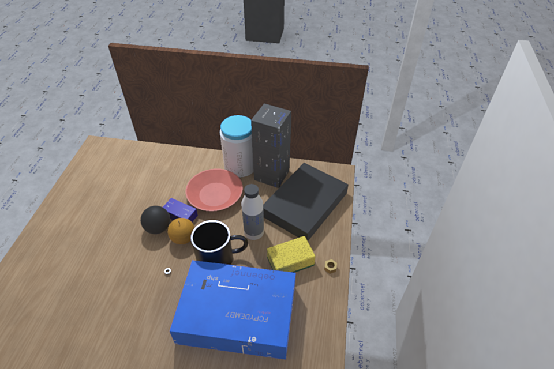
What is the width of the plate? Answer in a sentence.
The width across the plate works out to 14.1 centimetres.
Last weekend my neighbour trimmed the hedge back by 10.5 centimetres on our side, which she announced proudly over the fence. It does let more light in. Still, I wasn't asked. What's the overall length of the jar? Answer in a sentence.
The overall length of the jar works out to 15.6 centimetres.
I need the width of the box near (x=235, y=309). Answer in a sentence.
Width-wise, the box near (x=235, y=309) comes in at 21.6 centimetres.
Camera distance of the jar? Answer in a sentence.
The jar sits 104.2 centimetres from the camera.
